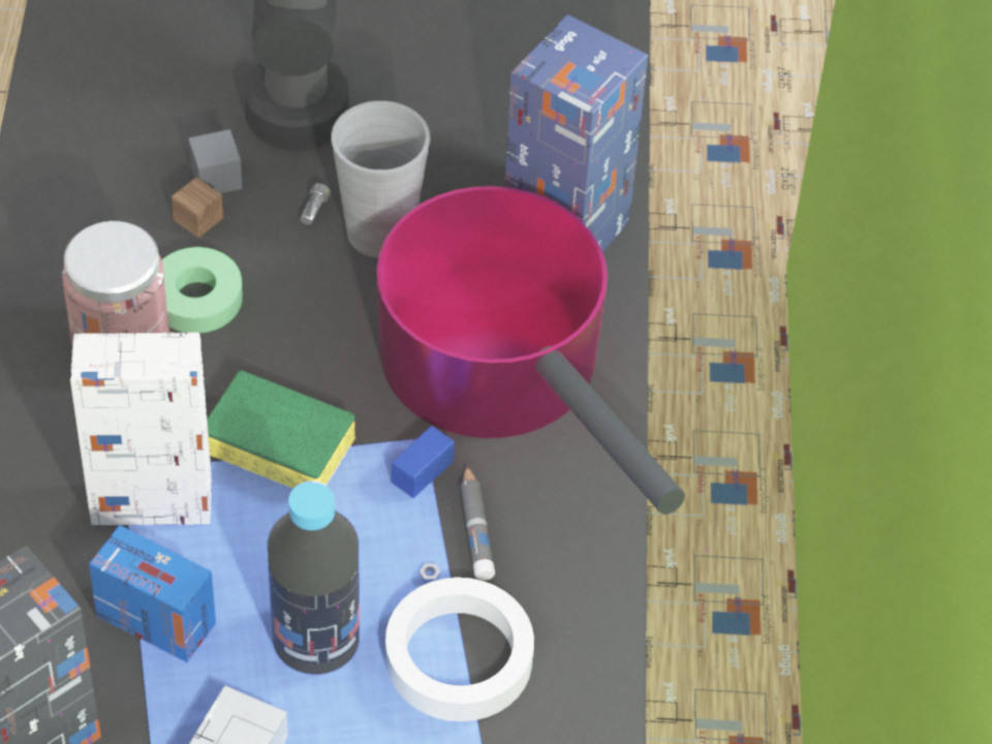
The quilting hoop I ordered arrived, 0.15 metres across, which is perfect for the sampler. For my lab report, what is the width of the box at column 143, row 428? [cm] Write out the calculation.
Distance from the camera ≈ 191.0 cm
Endpoints: (78, 433), (206, 423)
Size in pixels = √((206 − 78)² + (433 − 423)²) = 128 px
Focal length ≈ 2740 px
Real size = distance from the camera × size in pixels ÷ focal length = 191.0 × 128 ÷ 2740 = 8.9 cm
